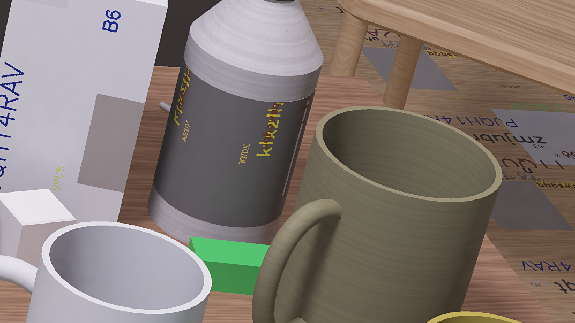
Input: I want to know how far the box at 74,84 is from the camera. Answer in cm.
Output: 112.1 cm
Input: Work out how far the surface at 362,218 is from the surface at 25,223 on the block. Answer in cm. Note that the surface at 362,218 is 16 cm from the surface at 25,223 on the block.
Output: 16 cm
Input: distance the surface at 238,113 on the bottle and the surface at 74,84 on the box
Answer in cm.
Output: 7.9 cm
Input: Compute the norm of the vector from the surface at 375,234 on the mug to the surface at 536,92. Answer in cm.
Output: 240.5 cm
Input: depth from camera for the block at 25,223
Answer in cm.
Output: 107.6 cm
